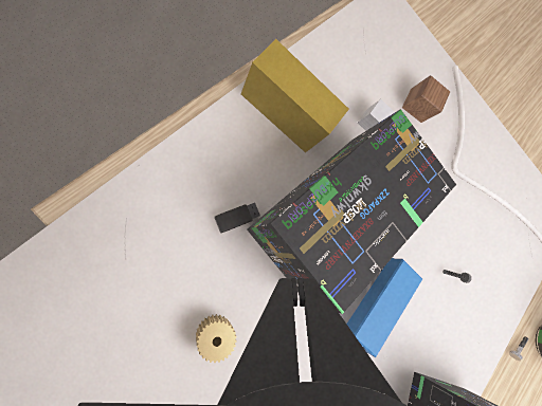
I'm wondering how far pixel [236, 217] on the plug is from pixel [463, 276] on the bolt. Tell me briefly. Roughly 273 millimetres in a straight line.
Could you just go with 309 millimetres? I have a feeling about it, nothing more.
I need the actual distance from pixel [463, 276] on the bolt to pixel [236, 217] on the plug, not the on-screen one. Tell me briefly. Estimated: 273 millimetres.
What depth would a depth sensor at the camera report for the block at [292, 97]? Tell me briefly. The block at [292, 97] sits about 247 millimetres away.
